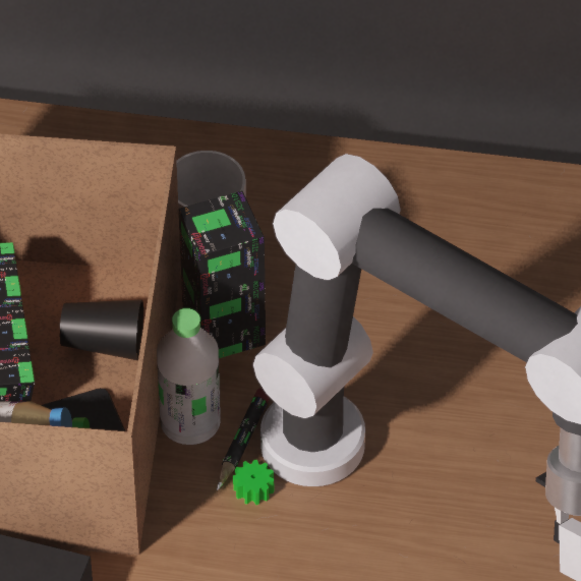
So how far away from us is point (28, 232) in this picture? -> about 3.98 metres
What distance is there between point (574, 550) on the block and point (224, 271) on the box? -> about 0.52 metres
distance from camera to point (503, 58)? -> about 4.1 metres
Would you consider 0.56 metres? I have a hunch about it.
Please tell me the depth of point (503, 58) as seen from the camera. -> about 4.1 metres
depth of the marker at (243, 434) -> about 3.85 metres
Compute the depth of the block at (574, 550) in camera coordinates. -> about 3.6 metres
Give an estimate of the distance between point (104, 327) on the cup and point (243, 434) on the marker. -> about 0.2 metres
